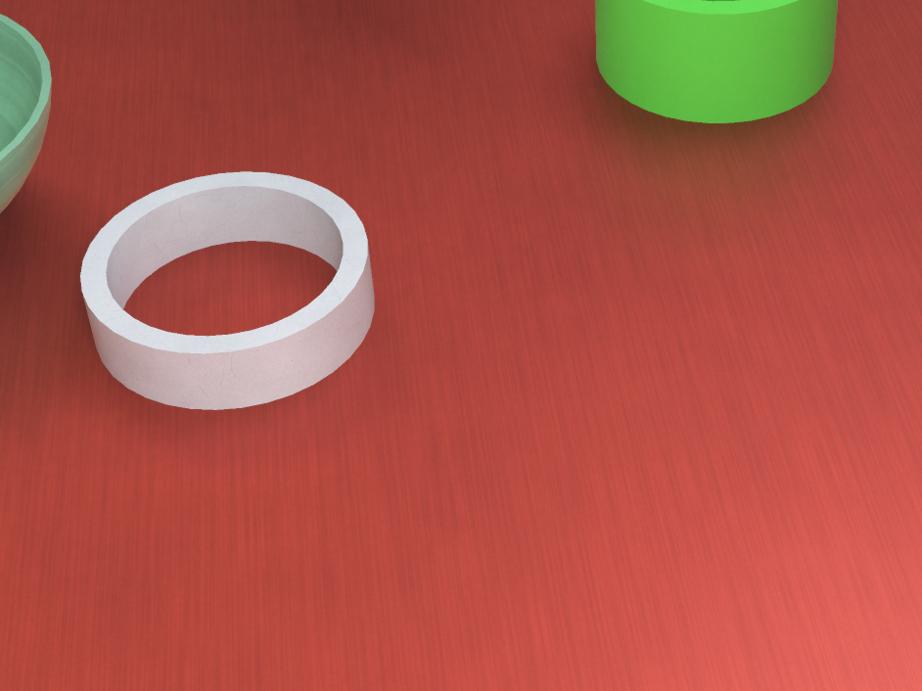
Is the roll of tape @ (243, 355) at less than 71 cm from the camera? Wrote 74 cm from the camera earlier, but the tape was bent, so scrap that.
yes
